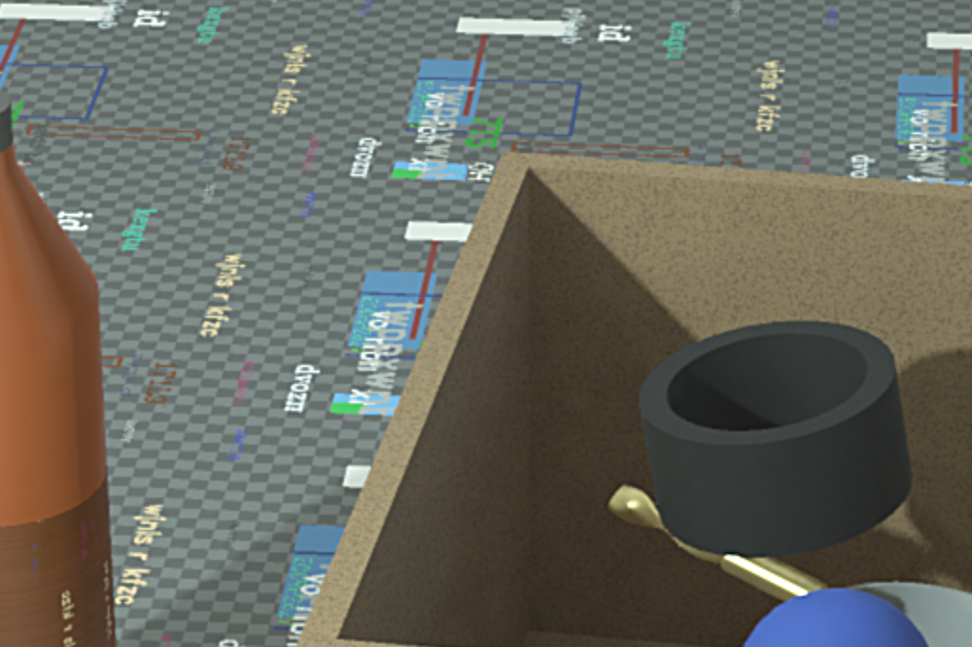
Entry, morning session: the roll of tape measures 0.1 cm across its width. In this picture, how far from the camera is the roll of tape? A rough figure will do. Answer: 1.8 m or so.
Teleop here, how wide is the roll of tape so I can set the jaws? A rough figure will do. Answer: Roughly 0.1 m. The 0.1 cm figure must have the wrong number or unit.
